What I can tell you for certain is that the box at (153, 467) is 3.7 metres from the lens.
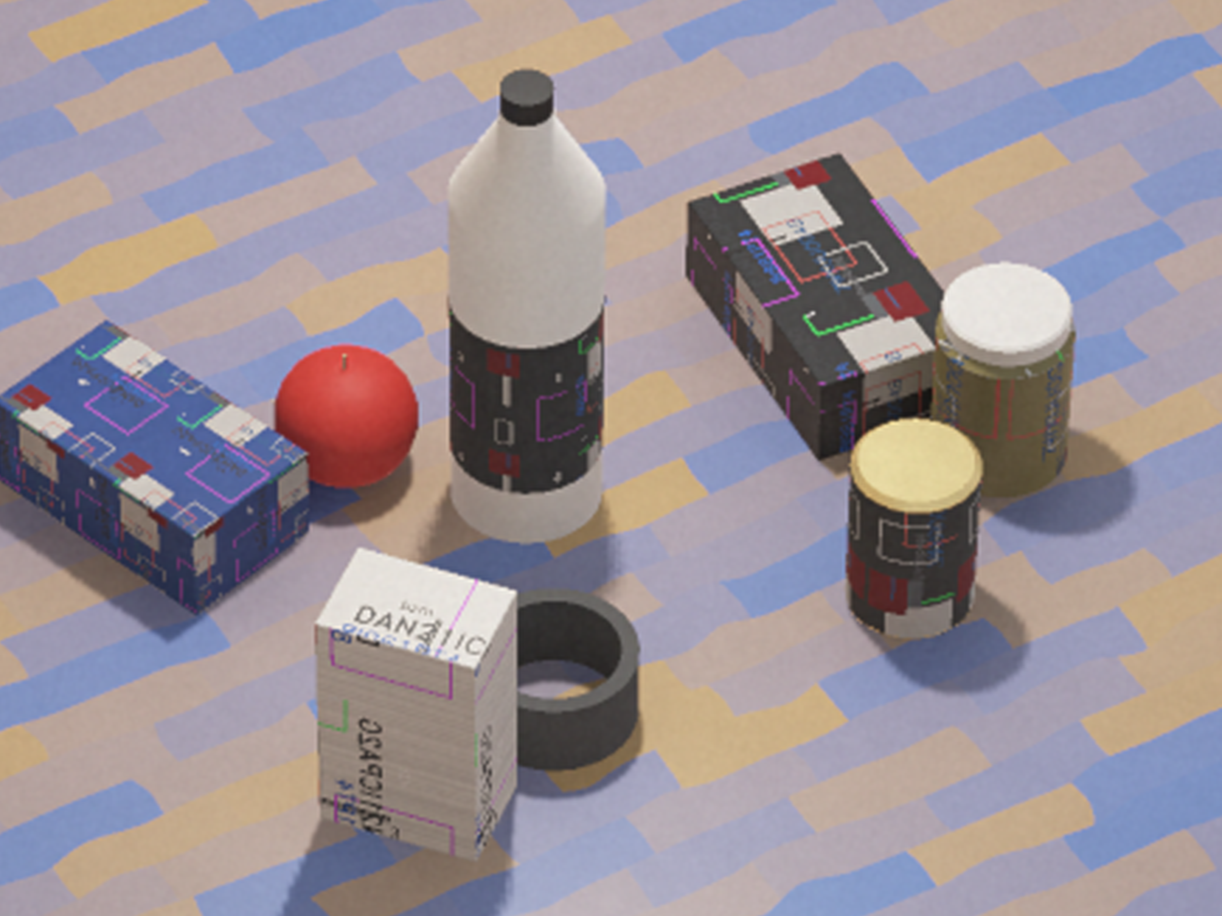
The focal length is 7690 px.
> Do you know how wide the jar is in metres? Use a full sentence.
The width across the jar works out to 0.07 metres.
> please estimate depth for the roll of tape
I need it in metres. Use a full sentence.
The camera sees the roll of tape at a depth of 3.68 metres.
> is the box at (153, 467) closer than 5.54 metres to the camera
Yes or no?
Yes.
